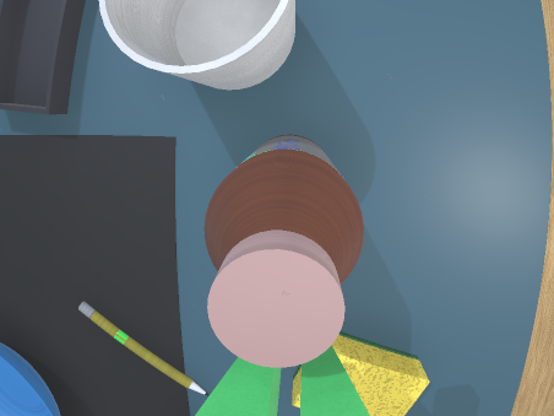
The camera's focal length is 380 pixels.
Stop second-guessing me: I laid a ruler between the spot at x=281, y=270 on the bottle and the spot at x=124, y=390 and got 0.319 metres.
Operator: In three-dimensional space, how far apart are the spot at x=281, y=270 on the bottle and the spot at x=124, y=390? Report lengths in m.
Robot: 0.319 metres
